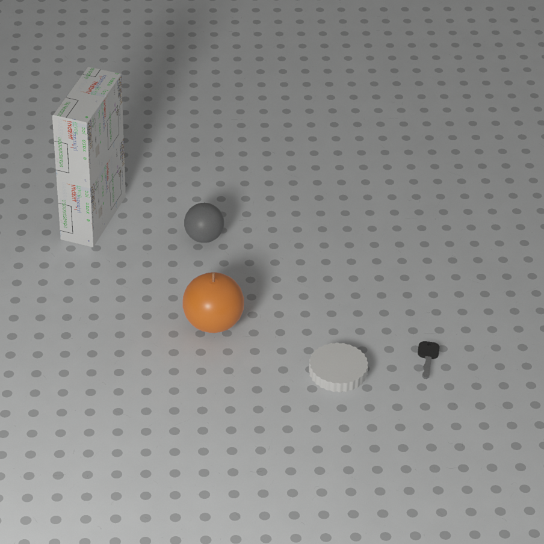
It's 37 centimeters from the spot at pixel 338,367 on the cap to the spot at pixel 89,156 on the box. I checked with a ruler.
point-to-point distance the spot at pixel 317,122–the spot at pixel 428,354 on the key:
45 centimeters
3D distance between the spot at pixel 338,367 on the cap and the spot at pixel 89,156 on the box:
37 centimeters
